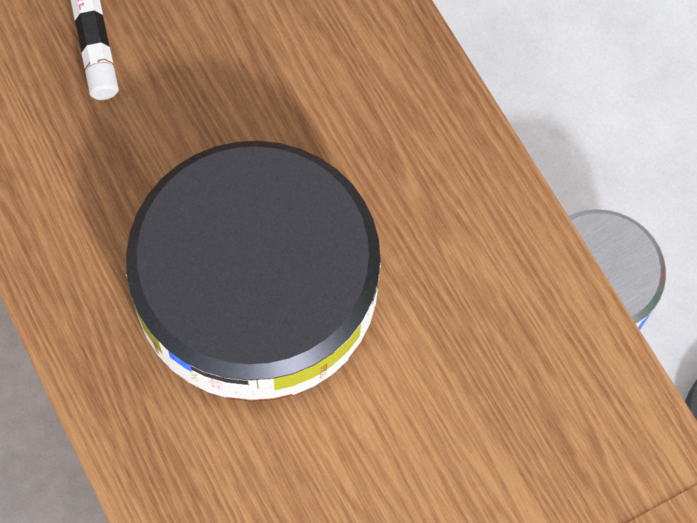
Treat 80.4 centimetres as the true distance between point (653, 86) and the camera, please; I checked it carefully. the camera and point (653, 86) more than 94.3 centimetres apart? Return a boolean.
false
